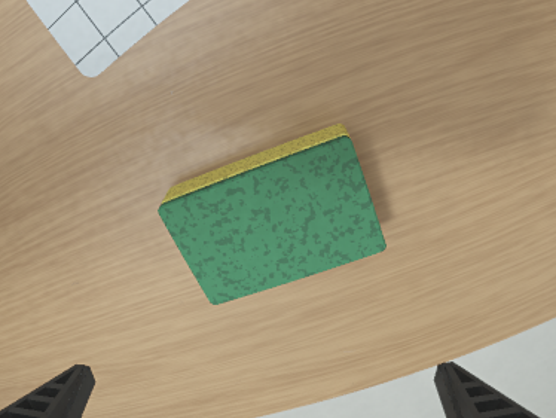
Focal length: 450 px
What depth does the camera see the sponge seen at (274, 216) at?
Roughly 229 millimetres.
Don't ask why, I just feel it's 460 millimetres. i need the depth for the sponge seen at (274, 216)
Estimated at 229 millimetres.
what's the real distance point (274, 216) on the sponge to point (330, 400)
~1596 millimetres
